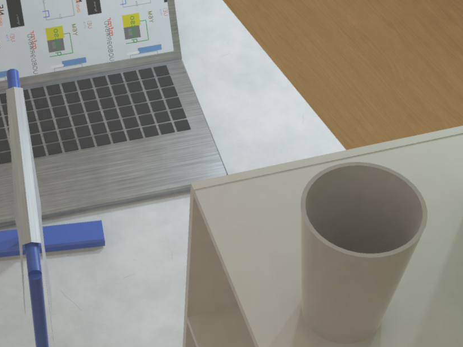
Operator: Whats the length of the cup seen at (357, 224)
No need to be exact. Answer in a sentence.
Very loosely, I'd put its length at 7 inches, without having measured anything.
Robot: The span of the cup seen at (357, 224) along its longest direction is 5 inches.
